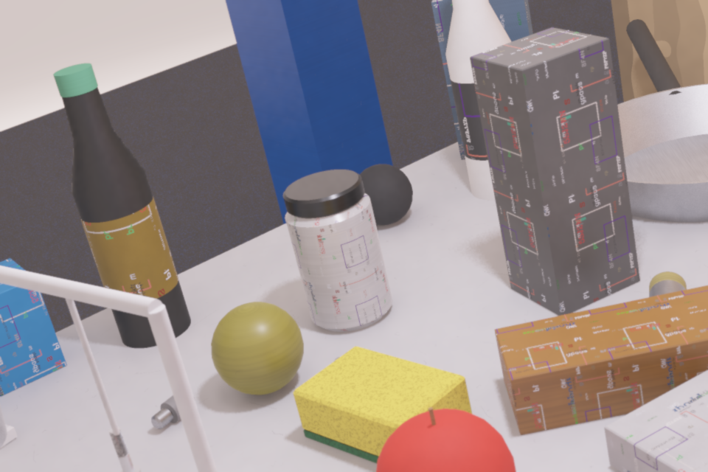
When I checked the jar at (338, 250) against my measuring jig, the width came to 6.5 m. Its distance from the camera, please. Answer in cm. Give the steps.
6.5 m can't be right, so I'll go by the picture.
True size ≈ 6.5 cm
Edge pixels: (296, 261), (379, 240)
Apparent size = sqrt((379 - 296)^2 + (261 - 240)^2) = 86 px
Focal length ≈ 1130 px
Depth = focal length * true size / apparent size = 1130 * 6.5 / 86 = 85.4 cm
